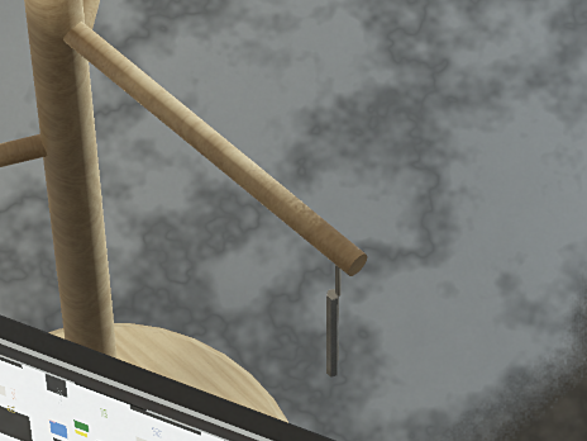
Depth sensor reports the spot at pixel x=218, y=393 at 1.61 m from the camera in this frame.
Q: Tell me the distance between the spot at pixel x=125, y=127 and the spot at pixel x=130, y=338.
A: 0.09 m
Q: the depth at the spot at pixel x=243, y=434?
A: 1.16 m
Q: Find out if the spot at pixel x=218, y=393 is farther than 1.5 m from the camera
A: Yes
